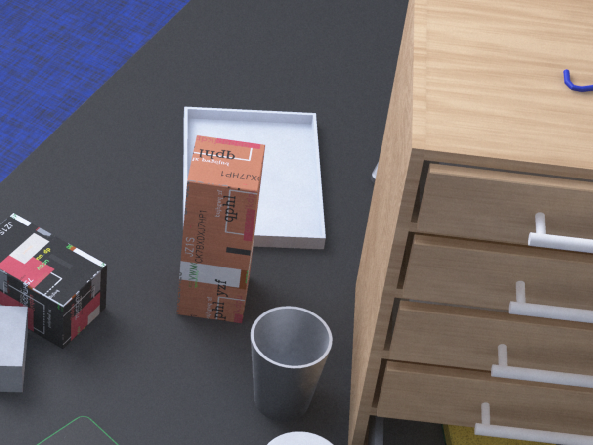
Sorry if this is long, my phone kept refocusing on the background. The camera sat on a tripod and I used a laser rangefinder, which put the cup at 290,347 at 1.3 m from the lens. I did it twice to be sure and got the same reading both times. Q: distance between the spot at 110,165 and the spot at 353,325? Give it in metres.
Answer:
Approximately 0.27 m
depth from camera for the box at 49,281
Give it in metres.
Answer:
Approximately 1.3 m
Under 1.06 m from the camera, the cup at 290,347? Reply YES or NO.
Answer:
NO
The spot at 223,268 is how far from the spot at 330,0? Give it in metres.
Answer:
Approximately 0.45 m
